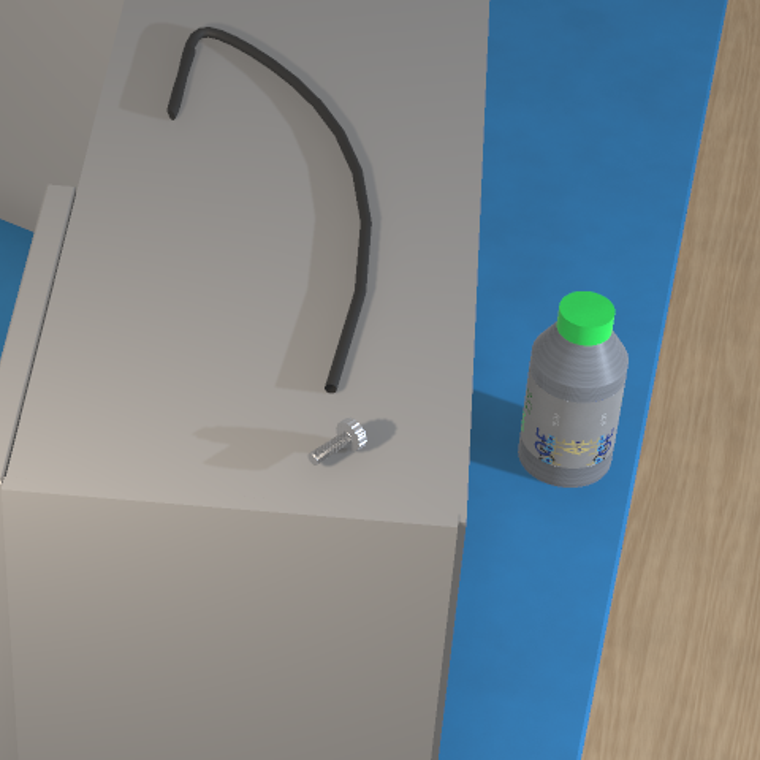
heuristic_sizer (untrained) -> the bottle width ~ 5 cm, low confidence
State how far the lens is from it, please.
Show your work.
True span ≈ 5.0 cm
Opposite edges: (528, 382), (620, 396)
Apparent span = √((620 − 528)² + (396 − 382)²) = 93 px
Focal length ≈ 2420 px
Distance = focal length × true span / apparent span = 2420 × 5.0 / 93 = 130.1 cm
